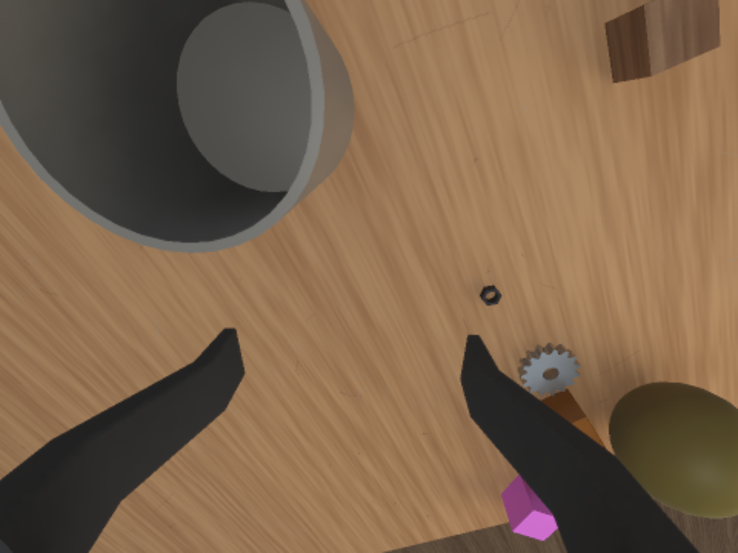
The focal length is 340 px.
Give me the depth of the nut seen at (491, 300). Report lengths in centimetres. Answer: 18.6cm.
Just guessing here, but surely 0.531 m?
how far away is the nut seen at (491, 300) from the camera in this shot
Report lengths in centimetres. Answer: 18.6cm.
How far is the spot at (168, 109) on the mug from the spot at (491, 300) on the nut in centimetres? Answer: 17.8cm.
